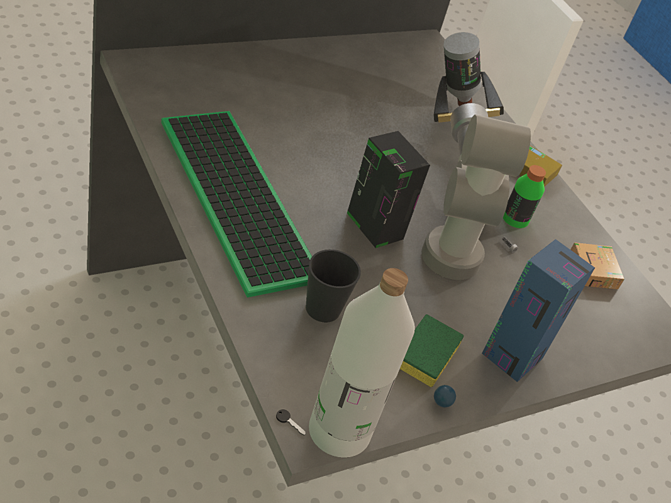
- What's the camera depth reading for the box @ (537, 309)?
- ~4.3 ft.
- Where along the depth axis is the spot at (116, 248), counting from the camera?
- ~7.2 ft.
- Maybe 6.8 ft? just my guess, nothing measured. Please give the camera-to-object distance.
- ~7.2 ft.
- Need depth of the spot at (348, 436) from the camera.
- ~4 ft.
